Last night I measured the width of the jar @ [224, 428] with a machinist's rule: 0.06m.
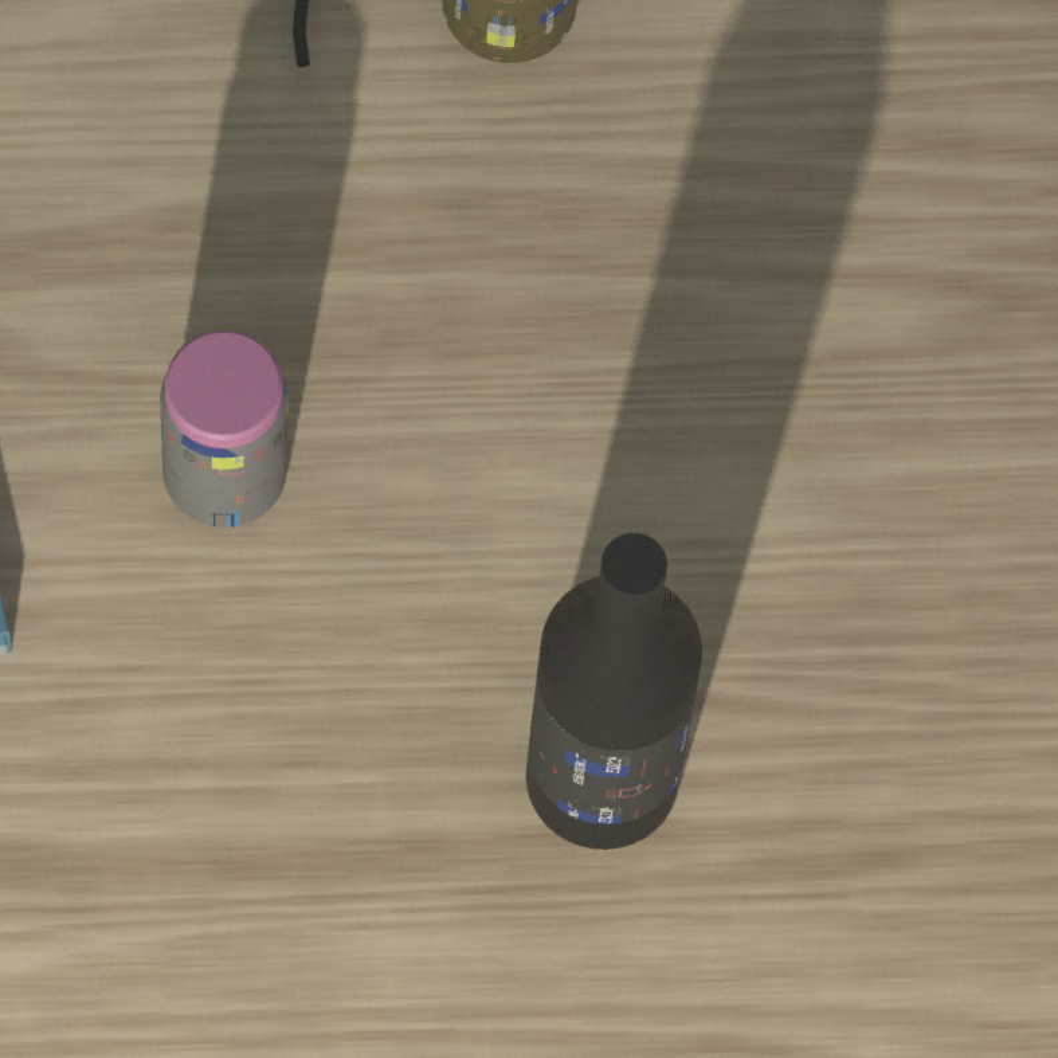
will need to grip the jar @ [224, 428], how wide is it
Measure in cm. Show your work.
Physical size ≈ 6.0 cm (given)
No estimate is needed, so the answer is 6.0 cm.
